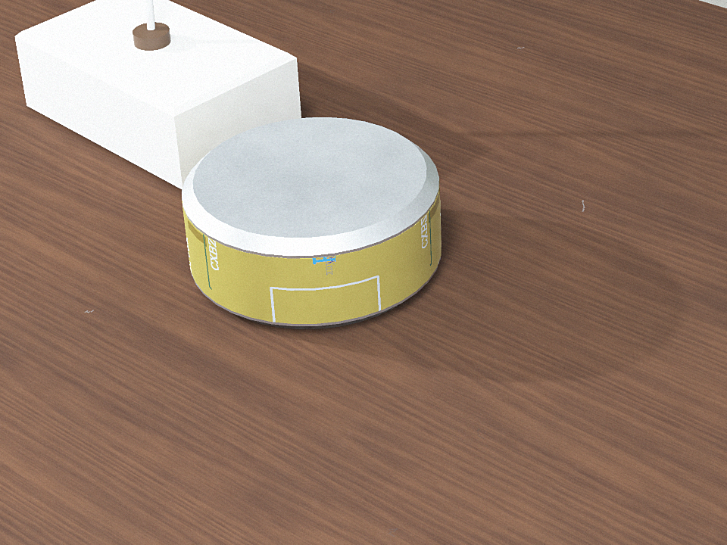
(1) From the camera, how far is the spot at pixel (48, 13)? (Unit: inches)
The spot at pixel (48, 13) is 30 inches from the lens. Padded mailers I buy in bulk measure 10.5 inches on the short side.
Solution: The spot at pixel (48, 13) has a depth from the camera of 30 inches.
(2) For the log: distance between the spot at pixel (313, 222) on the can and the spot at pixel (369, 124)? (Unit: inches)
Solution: The distance from the spot at pixel (313, 222) on the can to the spot at pixel (369, 124) is 2.4 inches.
